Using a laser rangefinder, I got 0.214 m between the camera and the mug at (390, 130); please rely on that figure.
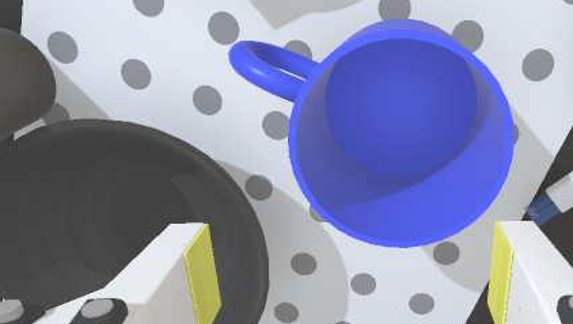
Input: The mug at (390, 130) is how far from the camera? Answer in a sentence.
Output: The depth of the mug at (390, 130) is 0.214 m.
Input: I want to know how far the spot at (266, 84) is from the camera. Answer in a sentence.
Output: The spot at (266, 84) sits 0.162 m from the camera.
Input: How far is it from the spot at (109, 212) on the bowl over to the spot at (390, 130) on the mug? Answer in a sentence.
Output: As the crow flies, the spot at (109, 212) on the bowl to the spot at (390, 130) on the mug is 0.143 m.
